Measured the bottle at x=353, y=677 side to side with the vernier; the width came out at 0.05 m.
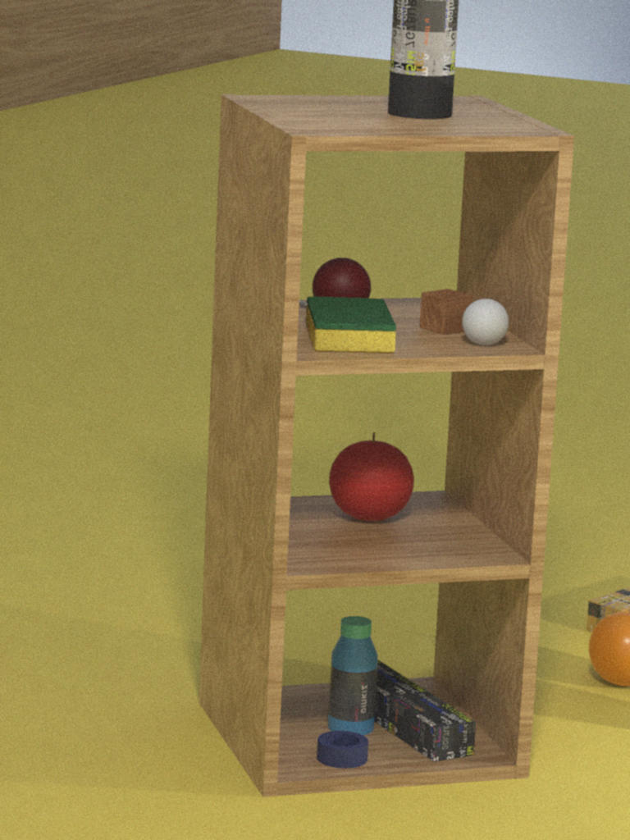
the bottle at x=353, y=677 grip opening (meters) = 0.05
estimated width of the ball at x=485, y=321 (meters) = 0.05
